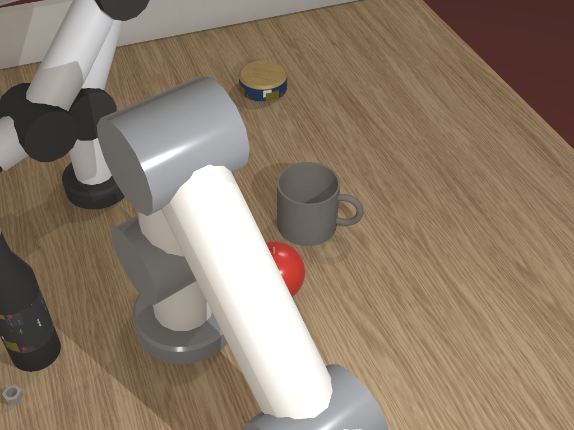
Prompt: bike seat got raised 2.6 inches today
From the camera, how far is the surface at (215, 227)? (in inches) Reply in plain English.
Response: The camera is separated from the surface at (215, 227) by 25.6 inches.

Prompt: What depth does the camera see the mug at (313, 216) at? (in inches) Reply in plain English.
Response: The distance from the camera to the mug at (313, 216) is 38.4 inches.

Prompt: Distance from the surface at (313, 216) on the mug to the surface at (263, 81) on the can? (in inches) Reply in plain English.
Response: Going straight from the surface at (263, 81) on the can to the surface at (313, 216) on the mug covers 14.1 inches.

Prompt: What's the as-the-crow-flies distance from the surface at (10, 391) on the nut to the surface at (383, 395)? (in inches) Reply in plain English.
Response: Taking depth into account, the surface at (10, 391) on the nut and the surface at (383, 395) are 17.3 inches apart.

